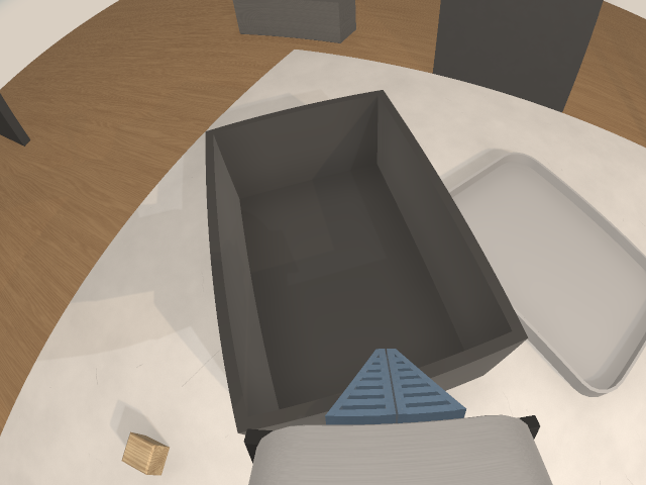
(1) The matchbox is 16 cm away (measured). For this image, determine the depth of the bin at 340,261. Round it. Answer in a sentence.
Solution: The distance between the lens and the bin at 340,261 is 31 cm.
